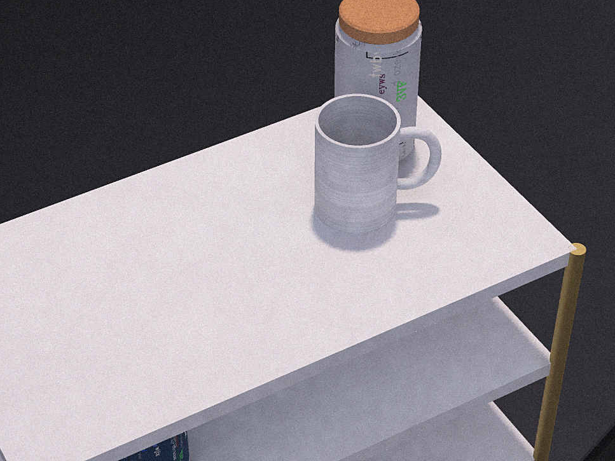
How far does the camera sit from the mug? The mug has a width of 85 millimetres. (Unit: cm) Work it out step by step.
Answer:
Physical size = 8.5 cm (given)
Edge pixels: (315, 164), (439, 164)
Size in pixels = 439 − 315 = 124 px
Focal length ≈ 1420 px
Distance = focal length × physical size / size in pixels = 1420 × 8.5 / 124 = 97.3 cm
